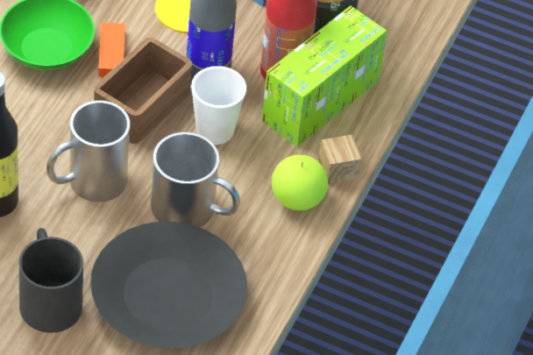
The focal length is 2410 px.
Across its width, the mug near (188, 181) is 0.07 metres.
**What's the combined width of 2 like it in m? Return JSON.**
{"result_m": 0.14}

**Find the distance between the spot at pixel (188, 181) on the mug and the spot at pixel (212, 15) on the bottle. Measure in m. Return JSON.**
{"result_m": 0.16}

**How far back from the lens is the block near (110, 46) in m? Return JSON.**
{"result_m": 2.42}

